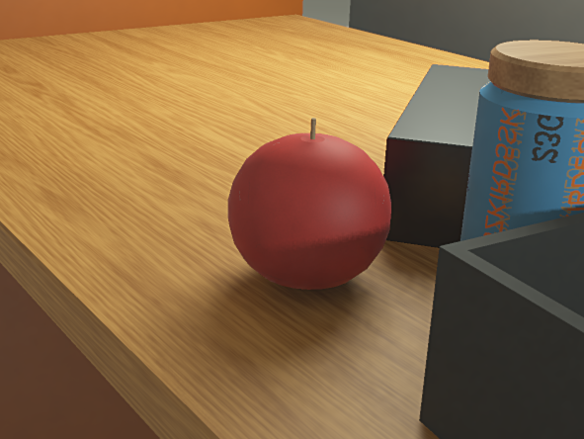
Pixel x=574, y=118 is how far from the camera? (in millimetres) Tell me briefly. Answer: The z-distance from the camera to pixel x=574, y=118 is 335mm.
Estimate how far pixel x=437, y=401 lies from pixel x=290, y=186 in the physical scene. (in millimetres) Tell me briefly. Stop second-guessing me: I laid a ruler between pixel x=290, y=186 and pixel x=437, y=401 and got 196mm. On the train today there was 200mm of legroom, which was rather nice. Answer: Taking depth into account, pixel x=290, y=186 and pixel x=437, y=401 are 196mm apart.
